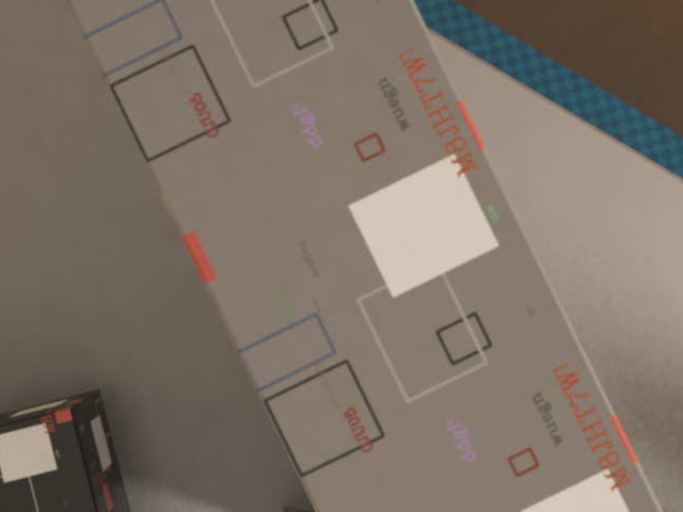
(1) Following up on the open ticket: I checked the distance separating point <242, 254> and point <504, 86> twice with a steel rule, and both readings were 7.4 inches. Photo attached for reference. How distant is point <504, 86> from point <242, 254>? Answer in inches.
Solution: The stated value is 7.4 inches.
